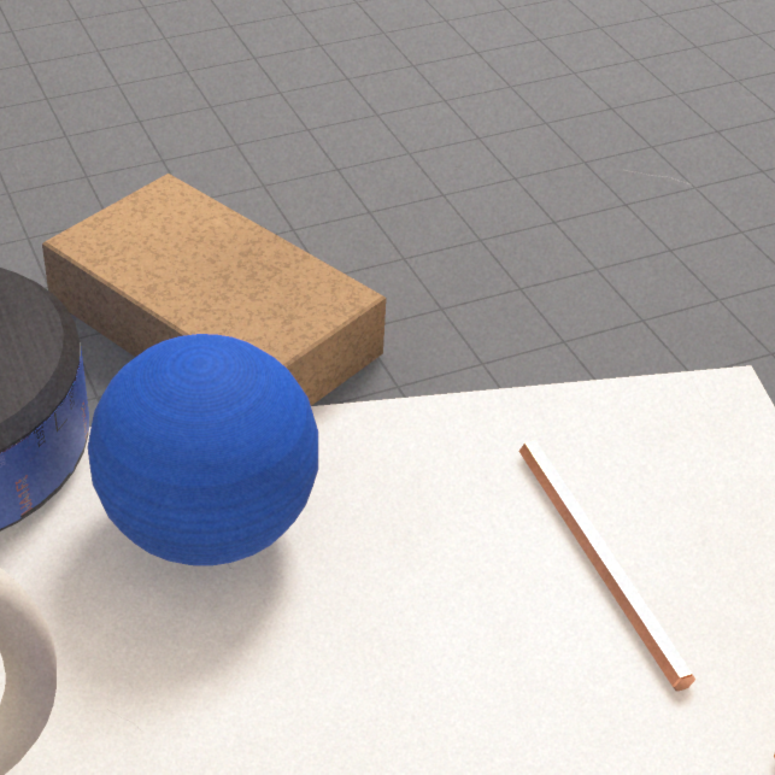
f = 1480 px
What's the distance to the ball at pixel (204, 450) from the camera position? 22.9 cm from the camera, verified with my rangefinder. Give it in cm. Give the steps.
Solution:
Distance from the camera = 22.9 cm (your figure)
There's nothing to calculate: the depth is 22.9 cm.
